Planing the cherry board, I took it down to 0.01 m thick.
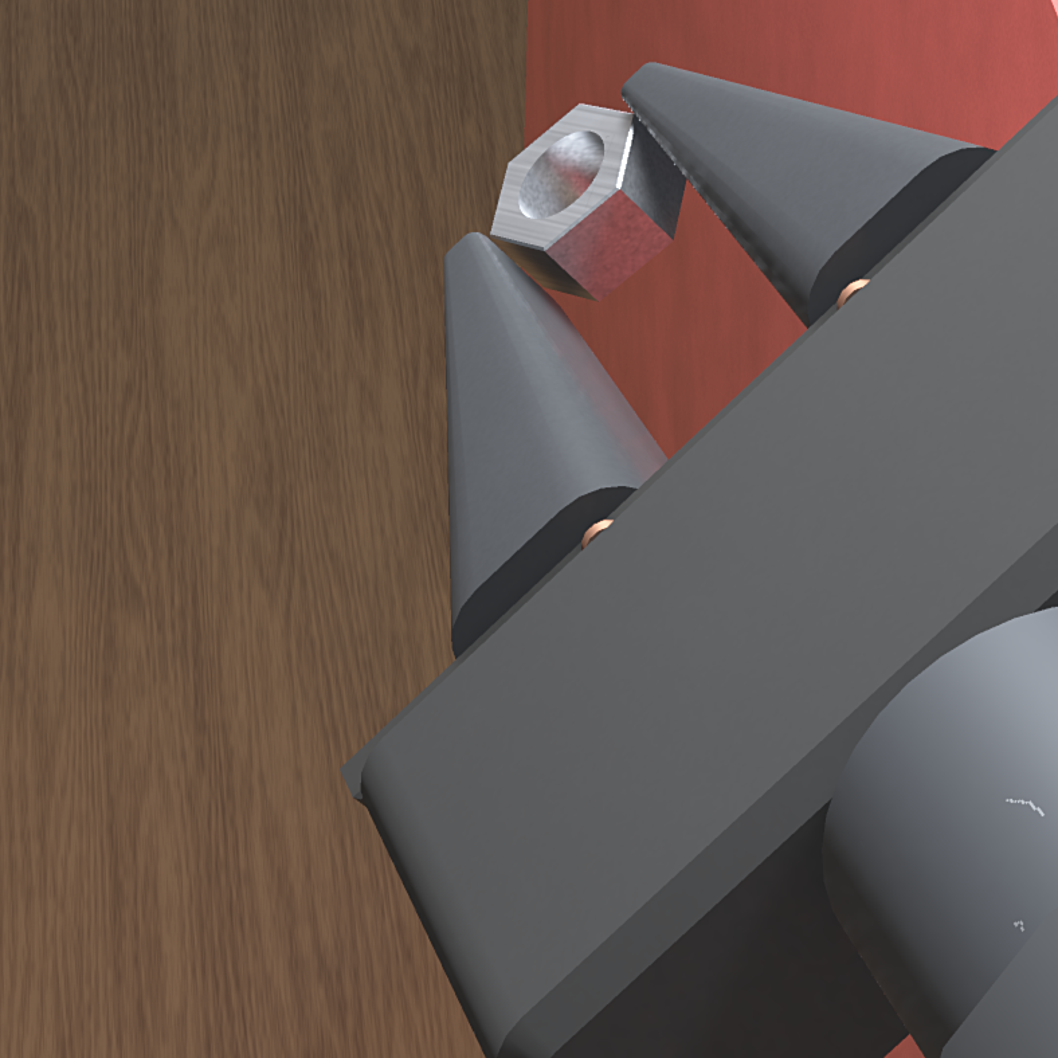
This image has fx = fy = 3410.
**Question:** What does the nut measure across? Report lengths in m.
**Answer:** approx. 0.021 m

